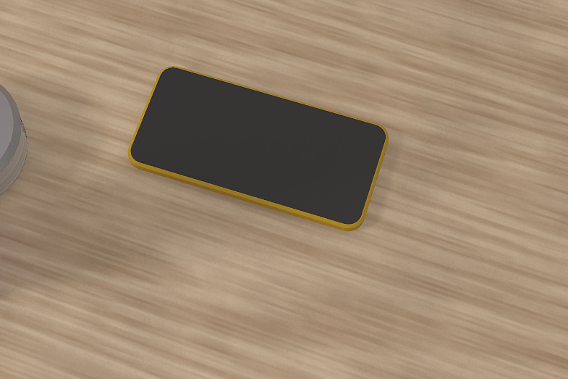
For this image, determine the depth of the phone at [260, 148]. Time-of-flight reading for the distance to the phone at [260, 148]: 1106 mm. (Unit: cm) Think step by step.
Depth = 110.6 cm, as given
There's nothing to calculate: the depth is 110.6 cm.
